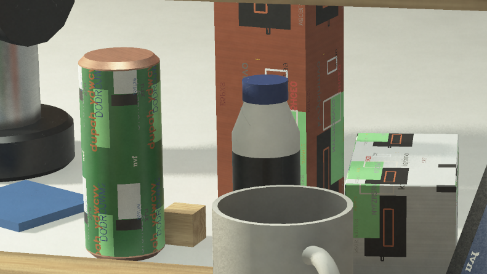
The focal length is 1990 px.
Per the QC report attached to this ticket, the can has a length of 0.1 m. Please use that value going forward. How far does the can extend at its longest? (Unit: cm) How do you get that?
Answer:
Actual size = 10.0 cm (as stated)
There's nothing to calculate: the length is 10.0 cm.
